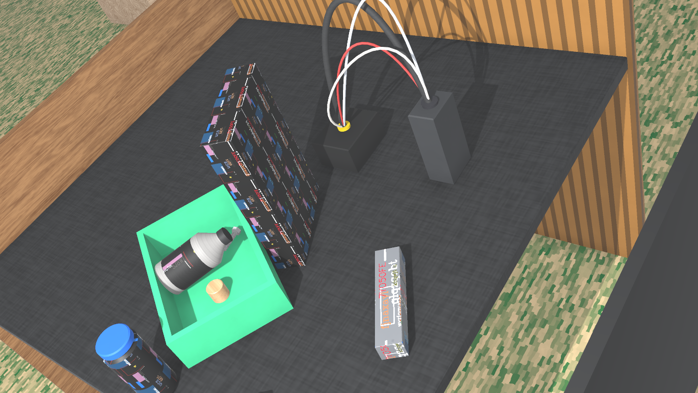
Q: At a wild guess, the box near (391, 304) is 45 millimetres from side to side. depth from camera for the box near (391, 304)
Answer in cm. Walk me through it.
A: Actual span ≈ 4.9 cm
Edge pixels: (374, 303), (406, 302)
Apparent span = √((406 − 374)² + (303 − 302)²) = 32 px
Focal length ≈ 710 px
Distance from the camera = focal length × actual span / apparent span = 710 × 4.9 / 32 = 108.7 cm
